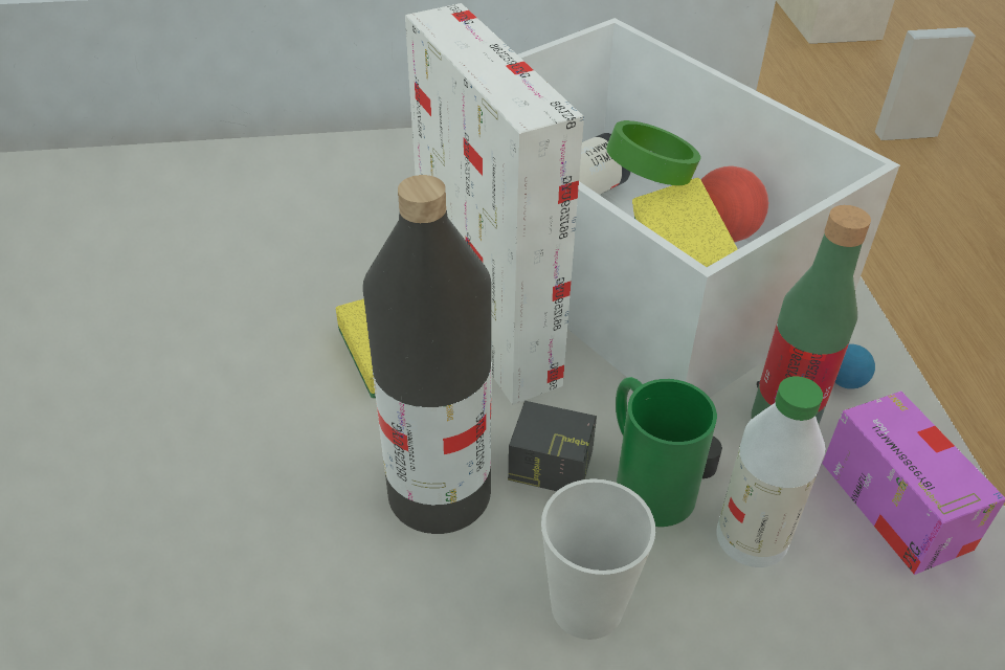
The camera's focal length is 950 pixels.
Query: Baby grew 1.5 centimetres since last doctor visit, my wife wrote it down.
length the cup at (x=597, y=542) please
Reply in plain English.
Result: The true length of the cup at (x=597, y=542), not its pixel size, is 11.6 centimetres.
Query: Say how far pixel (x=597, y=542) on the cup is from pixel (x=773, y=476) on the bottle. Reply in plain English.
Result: As the crow flies, pixel (x=597, y=542) on the cup to pixel (x=773, y=476) on the bottle is 14.1 centimetres.
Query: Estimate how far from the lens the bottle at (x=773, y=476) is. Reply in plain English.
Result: The z-distance from the camera to the bottle at (x=773, y=476) is 68 centimetres.
